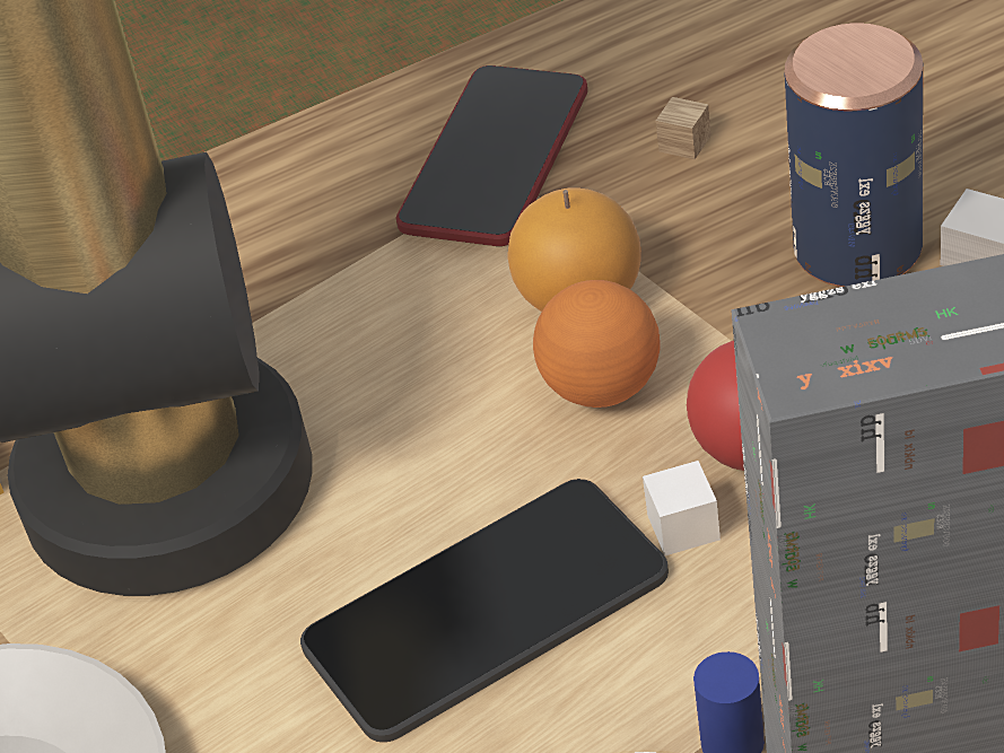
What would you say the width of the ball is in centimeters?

6 centimeters.

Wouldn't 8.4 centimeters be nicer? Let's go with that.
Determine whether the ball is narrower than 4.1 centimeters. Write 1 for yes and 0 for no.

0

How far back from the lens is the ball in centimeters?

109.8 centimeters.

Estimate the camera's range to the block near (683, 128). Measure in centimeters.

125.2 centimeters.

